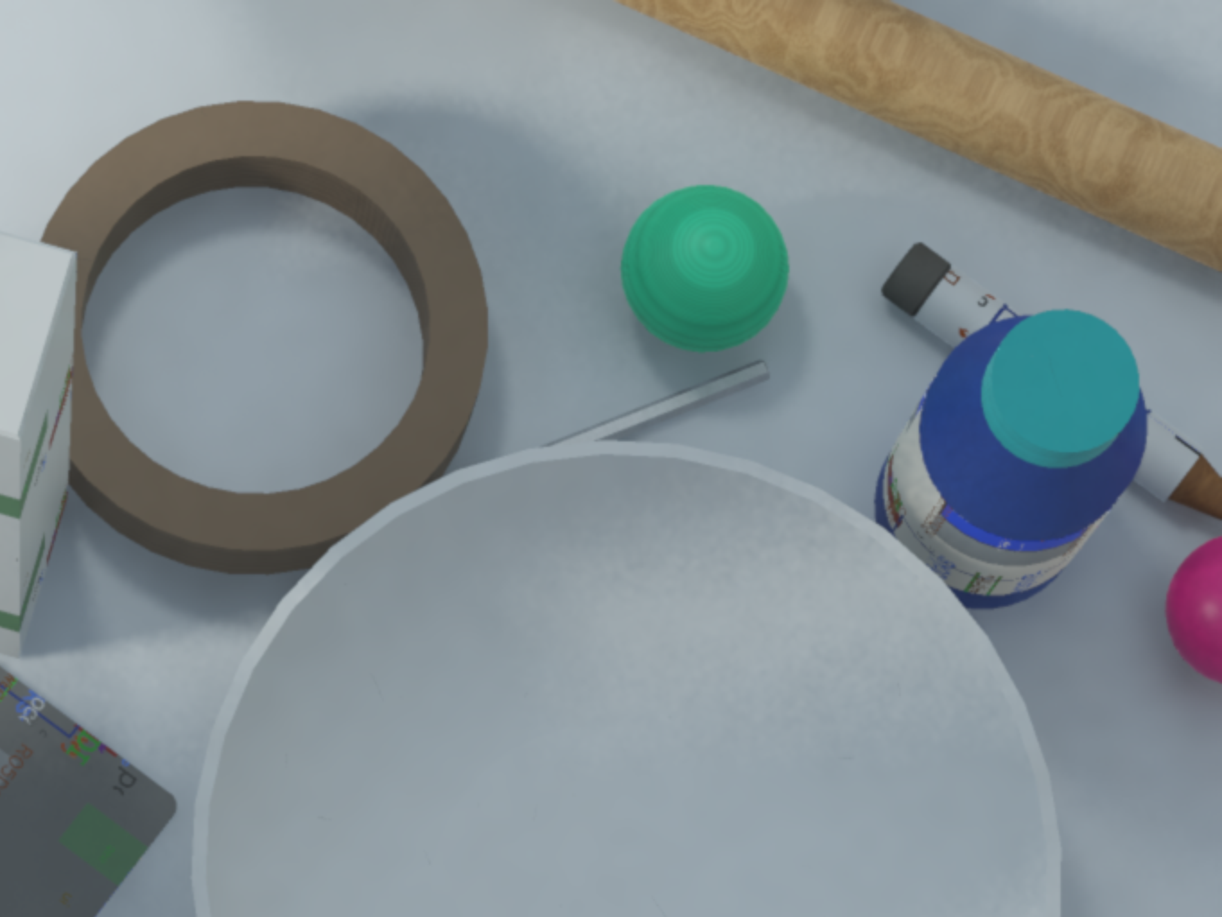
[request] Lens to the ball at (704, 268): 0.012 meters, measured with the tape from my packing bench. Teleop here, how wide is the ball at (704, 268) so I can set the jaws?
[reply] about 0.04 meters
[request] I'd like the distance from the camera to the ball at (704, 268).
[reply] Roughly 1.28 meters. The 0.012 meters figure must have the wrong number or unit.
